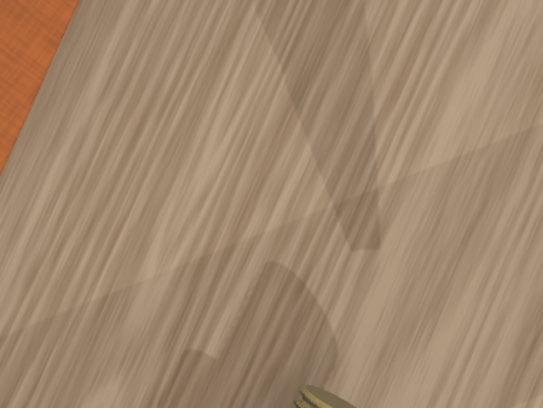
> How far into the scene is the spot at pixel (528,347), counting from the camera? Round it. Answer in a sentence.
The spot at pixel (528,347) sits 6 inches from the camera.
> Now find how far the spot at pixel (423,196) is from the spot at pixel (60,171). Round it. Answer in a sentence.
The distance from the spot at pixel (60,171) to the spot at pixel (423,196) is 4 inches.
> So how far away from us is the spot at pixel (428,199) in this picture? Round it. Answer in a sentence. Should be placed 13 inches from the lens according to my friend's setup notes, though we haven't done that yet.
The camera sees the spot at pixel (428,199) at a depth of 6 inches.
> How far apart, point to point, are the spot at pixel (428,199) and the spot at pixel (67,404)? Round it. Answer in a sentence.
The 3D distance between the spot at pixel (428,199) and the spot at pixel (67,404) comes to 5 inches.
